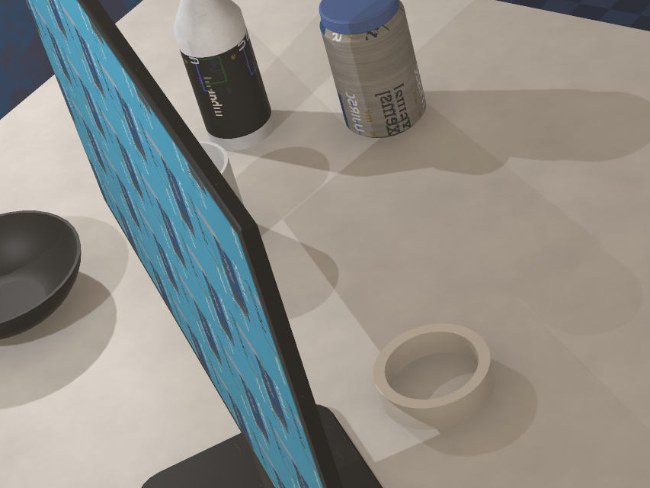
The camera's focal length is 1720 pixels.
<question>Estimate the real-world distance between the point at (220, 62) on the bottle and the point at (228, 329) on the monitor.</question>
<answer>Roughly 68.6 cm</answer>
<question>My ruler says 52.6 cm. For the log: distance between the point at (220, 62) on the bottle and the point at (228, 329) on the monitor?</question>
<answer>52.6 cm</answer>
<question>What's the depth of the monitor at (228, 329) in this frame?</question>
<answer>Roughly 74.8 cm</answer>
